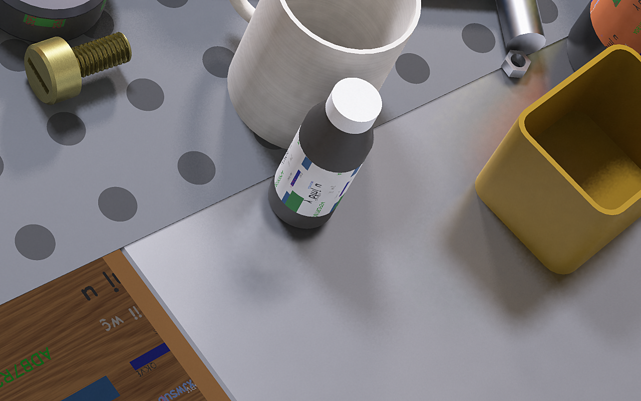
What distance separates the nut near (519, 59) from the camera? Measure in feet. 4.6
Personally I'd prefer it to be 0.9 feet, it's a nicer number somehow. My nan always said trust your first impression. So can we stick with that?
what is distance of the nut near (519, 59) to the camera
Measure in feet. 4.6
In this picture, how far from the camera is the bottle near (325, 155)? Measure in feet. 4
